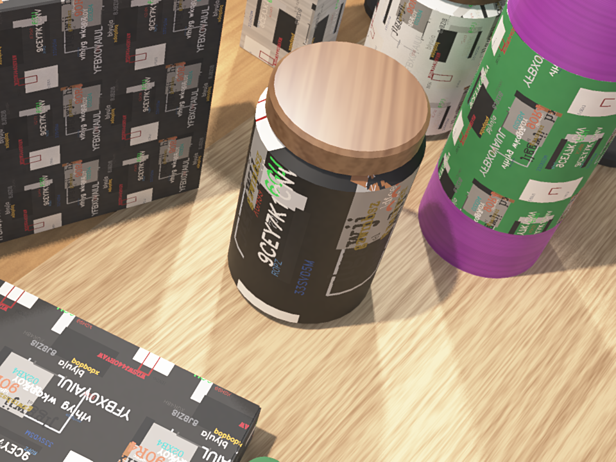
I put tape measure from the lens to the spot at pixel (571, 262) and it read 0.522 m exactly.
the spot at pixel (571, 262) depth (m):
0.522
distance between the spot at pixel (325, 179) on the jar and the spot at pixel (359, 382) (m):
0.117
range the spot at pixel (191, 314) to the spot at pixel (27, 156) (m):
0.107
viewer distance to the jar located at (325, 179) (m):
0.379
